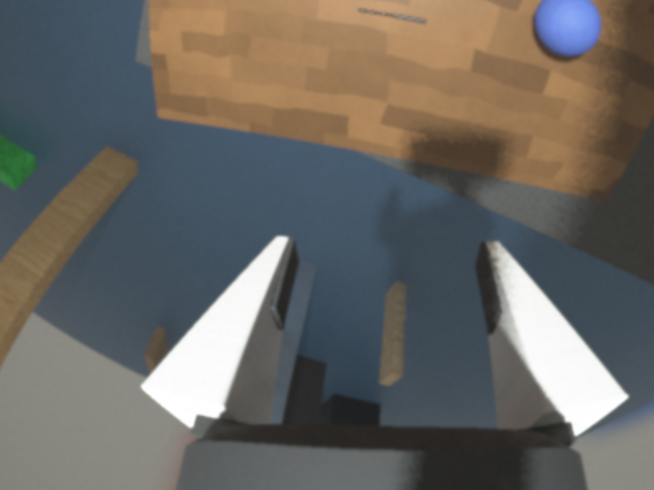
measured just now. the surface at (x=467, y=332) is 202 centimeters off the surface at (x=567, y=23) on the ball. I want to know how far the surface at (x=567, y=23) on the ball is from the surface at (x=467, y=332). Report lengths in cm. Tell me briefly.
From what you told me, 202 centimeters.

